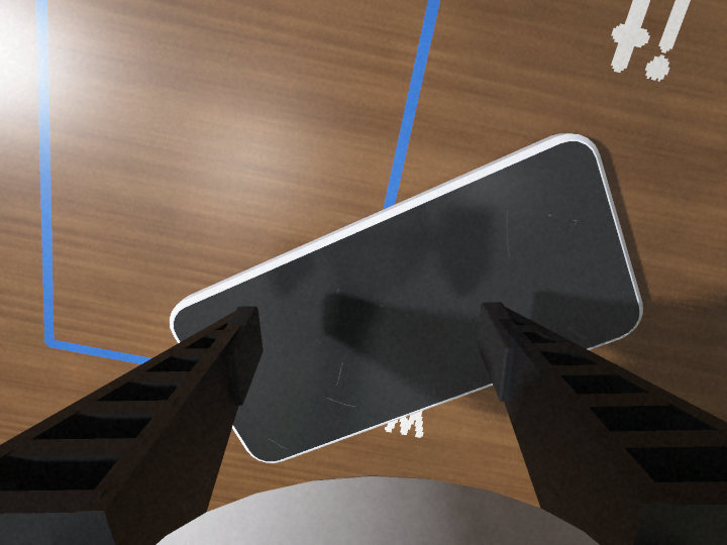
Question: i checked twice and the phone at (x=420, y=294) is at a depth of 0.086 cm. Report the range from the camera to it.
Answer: About 15.2 cm, going by the photo. Is 0.086 cm a typo?

